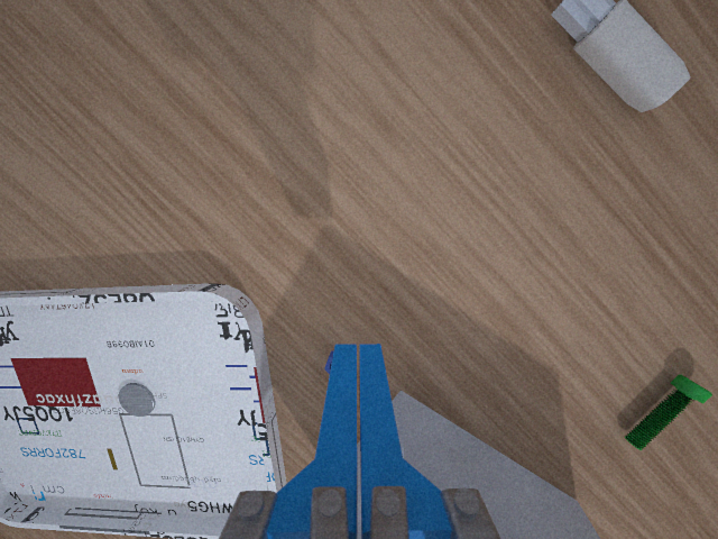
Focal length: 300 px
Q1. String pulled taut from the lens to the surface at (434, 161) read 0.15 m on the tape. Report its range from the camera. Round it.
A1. 0.15 m

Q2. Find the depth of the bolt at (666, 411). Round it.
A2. About 0.16 m

